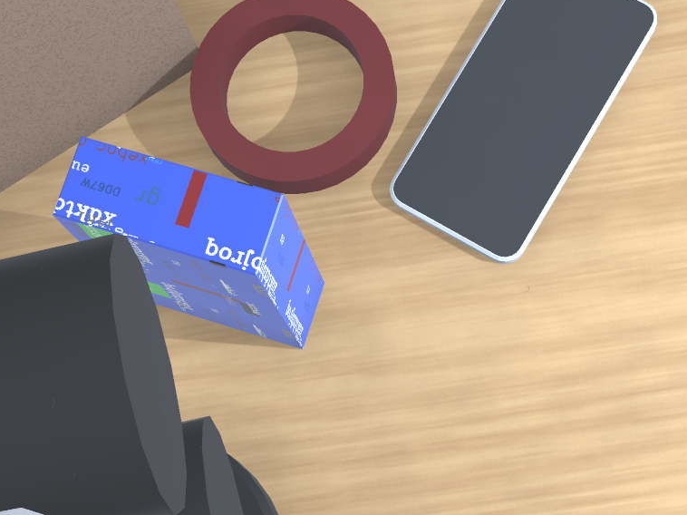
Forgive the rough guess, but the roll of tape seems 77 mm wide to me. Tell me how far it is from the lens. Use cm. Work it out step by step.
Actual span ≈ 10.7 cm
Endpoints: (206, 139), (384, 40)
Span in pixels = √((384 - 206)² + (139 - 40)²) = 204 px
Focal length ≈ 1630 px
Distance from the camera = focal length · actual span / span in pixels = 1630 · 10.7 / 204 = 85.5 cm
